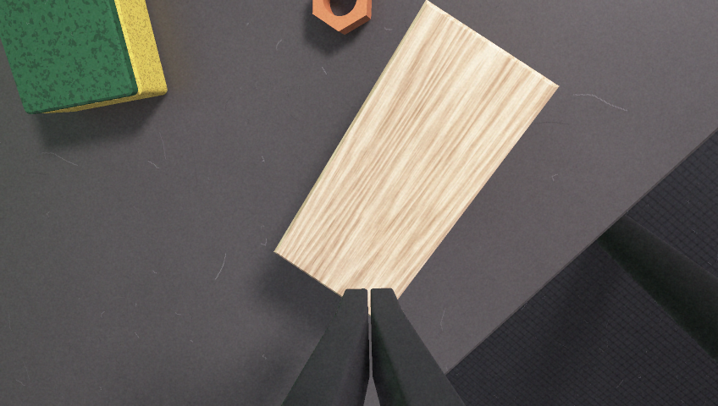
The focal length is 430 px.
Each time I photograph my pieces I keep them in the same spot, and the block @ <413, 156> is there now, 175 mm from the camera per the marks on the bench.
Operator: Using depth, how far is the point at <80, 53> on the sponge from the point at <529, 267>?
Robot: Approx. 269 mm.
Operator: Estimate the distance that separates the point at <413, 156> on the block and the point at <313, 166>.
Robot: Approx. 92 mm.
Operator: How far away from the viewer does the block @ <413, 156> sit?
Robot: 175 mm.
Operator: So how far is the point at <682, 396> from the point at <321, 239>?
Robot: Approx. 1362 mm.
